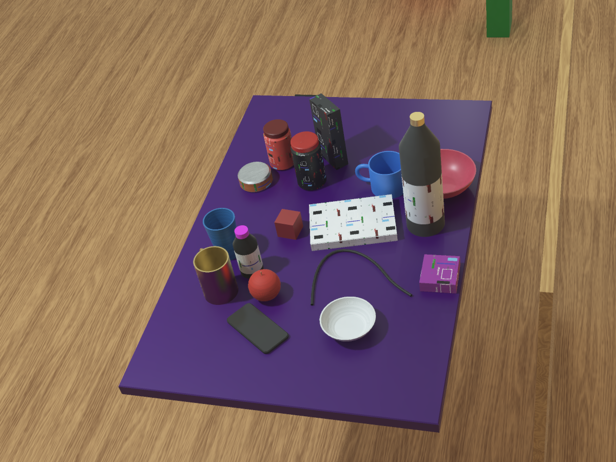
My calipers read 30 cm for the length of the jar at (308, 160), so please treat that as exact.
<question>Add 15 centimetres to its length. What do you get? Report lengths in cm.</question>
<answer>45 centimetres</answer>
